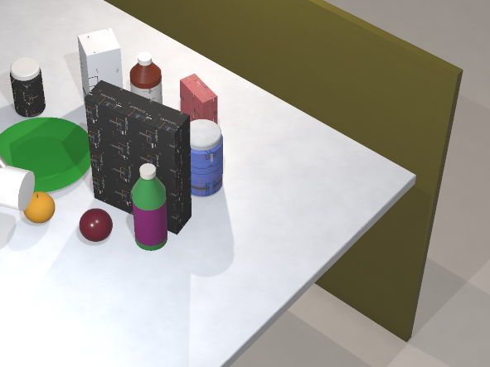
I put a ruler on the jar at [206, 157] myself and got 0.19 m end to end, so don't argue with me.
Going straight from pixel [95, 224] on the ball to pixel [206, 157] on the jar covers 0.3 m.
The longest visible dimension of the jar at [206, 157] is 0.19 m.
